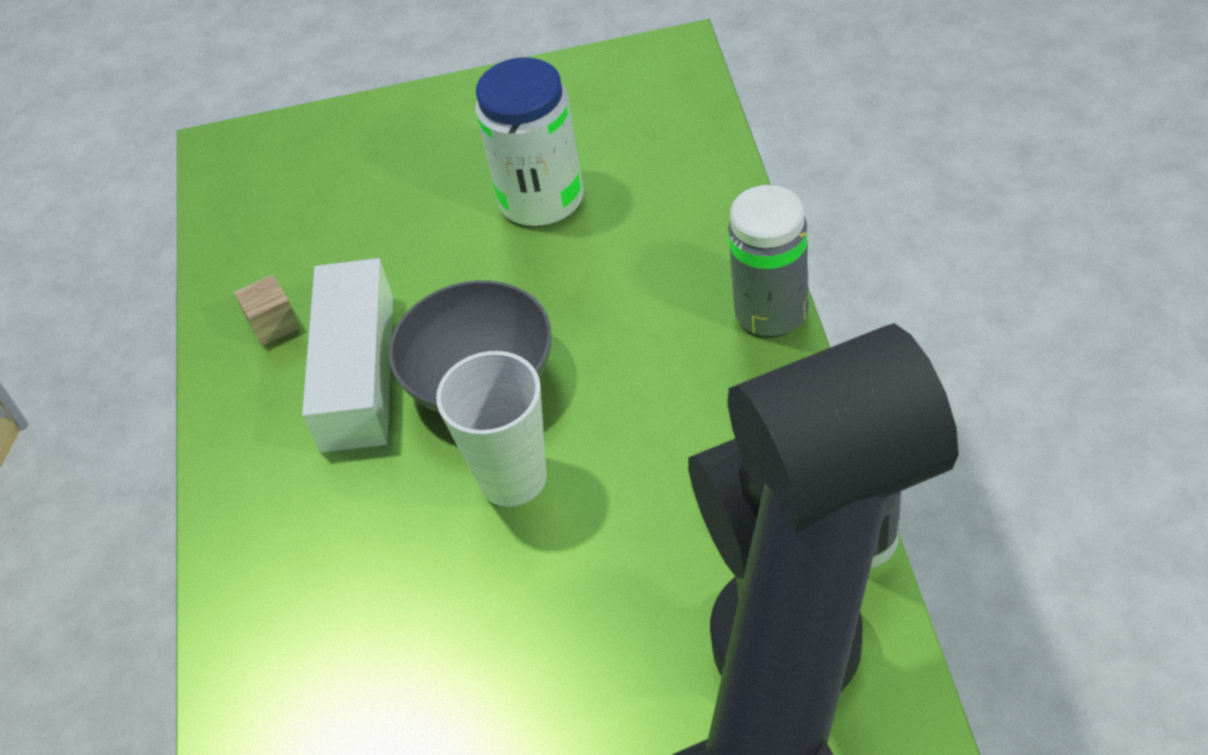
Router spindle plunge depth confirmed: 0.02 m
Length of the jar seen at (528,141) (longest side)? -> It comes to about 0.15 m.
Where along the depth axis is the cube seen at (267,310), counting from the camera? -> I'd estimate 1.29 m.
